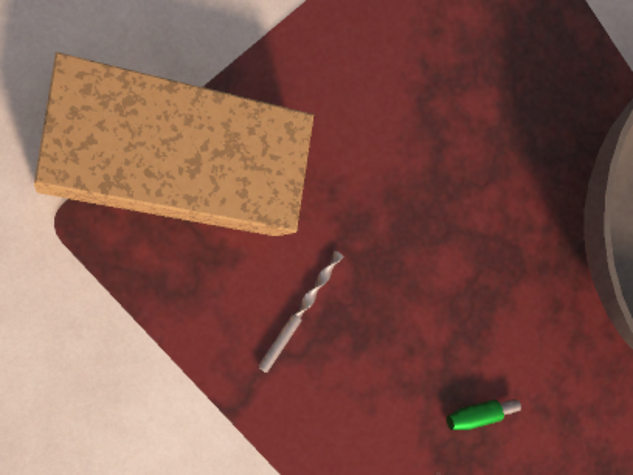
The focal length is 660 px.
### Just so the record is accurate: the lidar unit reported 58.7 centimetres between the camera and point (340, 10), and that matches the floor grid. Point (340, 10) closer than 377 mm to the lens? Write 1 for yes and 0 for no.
0

